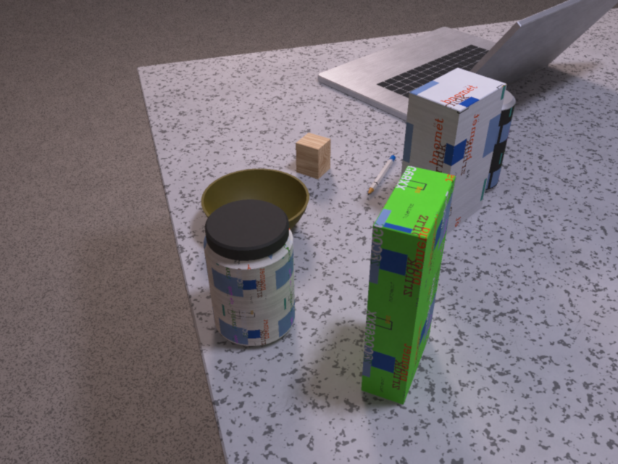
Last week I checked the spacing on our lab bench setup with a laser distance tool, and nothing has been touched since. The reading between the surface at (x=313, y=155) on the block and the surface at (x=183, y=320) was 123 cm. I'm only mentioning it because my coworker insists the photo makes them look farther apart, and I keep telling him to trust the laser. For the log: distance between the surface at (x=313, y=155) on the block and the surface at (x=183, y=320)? 123 cm
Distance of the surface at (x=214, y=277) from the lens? Approx. 73.9 cm
